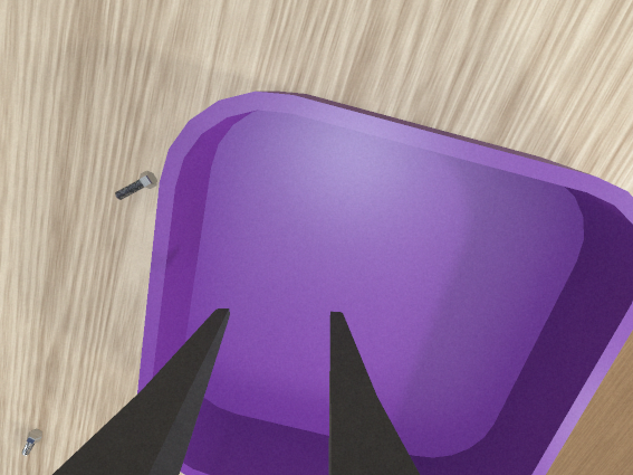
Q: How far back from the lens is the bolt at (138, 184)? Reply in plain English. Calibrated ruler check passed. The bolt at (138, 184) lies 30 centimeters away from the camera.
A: The range from the camera to the bolt at (138, 184) is 30 centimeters.
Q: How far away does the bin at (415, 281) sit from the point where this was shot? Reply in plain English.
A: Measured from the camera, the bin at (415, 281) is 31 centimeters away.
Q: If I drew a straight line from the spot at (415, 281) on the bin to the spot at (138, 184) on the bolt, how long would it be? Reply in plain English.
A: Straight-line distance, the spot at (415, 281) on the bin to the spot at (138, 184) on the bolt: 21 centimeters.
